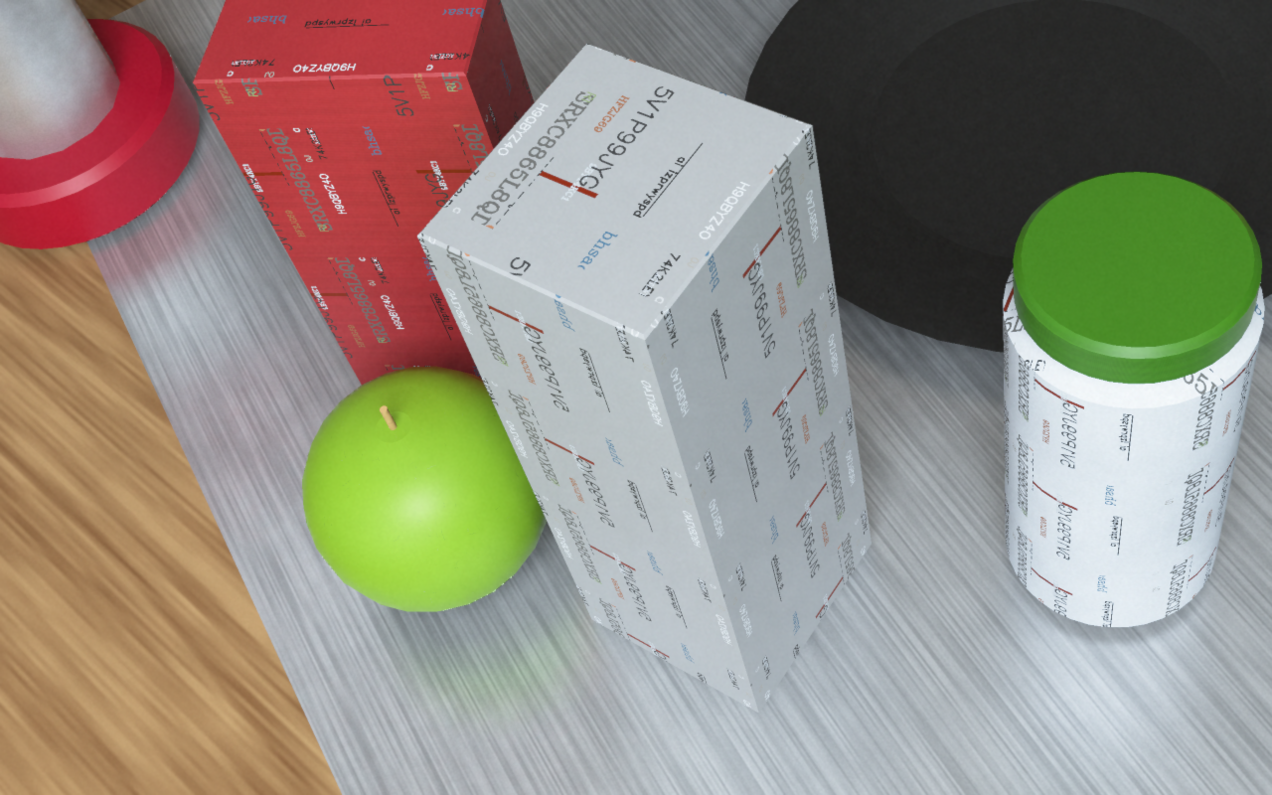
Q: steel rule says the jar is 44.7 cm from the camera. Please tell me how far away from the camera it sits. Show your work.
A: Distance from the camera ≈ 44.7 cm, as given
There's nothing to calculate: the depth is 44.7 cm.
